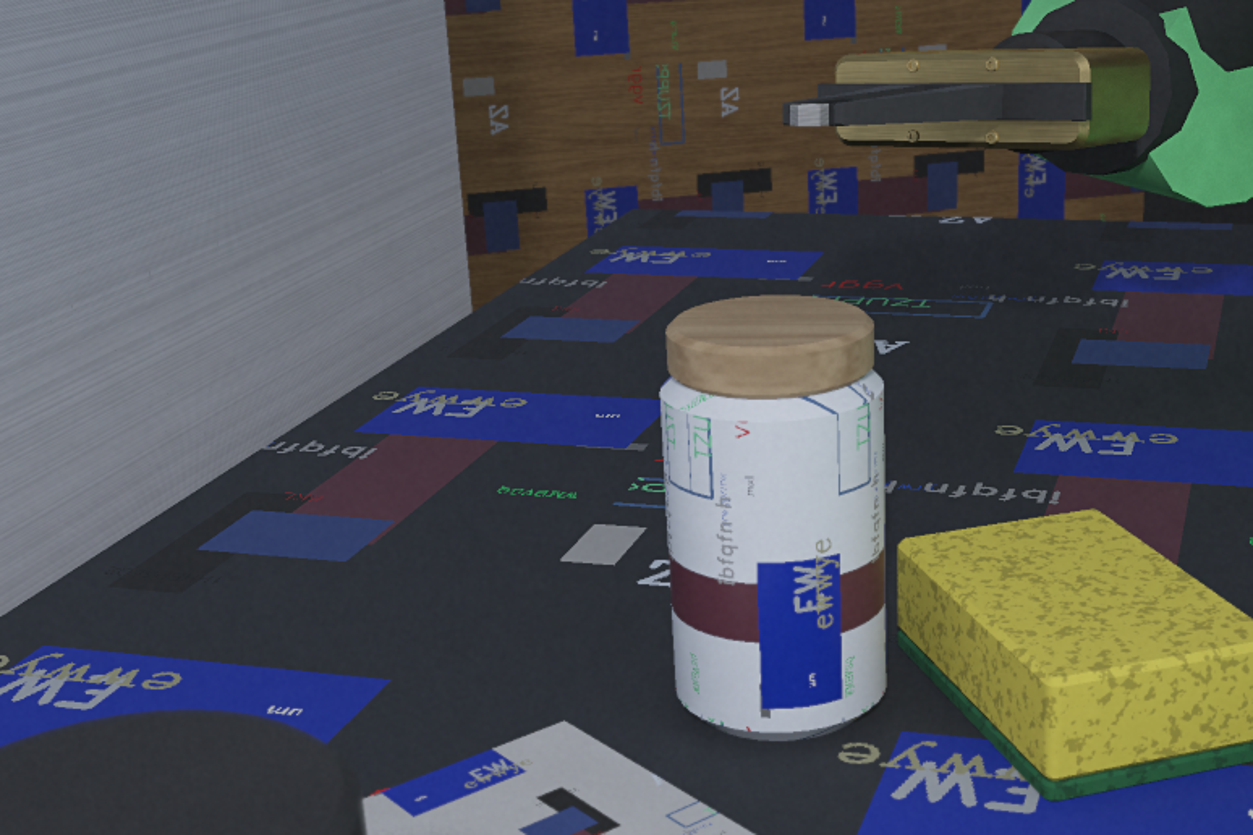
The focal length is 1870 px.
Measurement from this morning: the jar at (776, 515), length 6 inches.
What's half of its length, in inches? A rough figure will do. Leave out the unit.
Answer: 3
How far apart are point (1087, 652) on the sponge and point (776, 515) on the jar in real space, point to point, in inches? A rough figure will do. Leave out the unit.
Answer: 4
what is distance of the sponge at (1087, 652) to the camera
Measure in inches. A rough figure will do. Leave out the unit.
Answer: 24
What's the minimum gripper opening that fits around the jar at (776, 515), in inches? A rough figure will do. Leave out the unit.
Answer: 3
